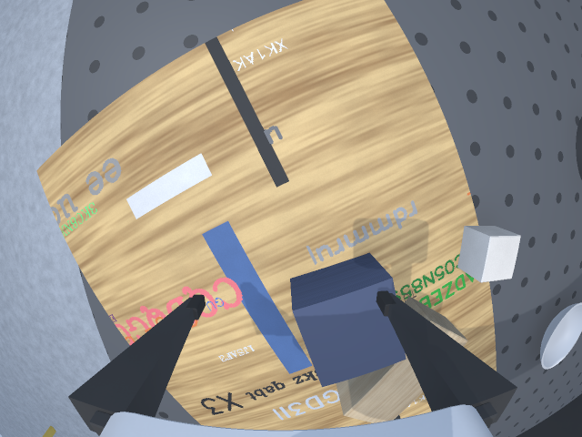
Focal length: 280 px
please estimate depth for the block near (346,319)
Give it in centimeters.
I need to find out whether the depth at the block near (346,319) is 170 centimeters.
15.6

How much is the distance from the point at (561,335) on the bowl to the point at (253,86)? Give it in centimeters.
46.1

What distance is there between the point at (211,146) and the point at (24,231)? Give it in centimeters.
162.5

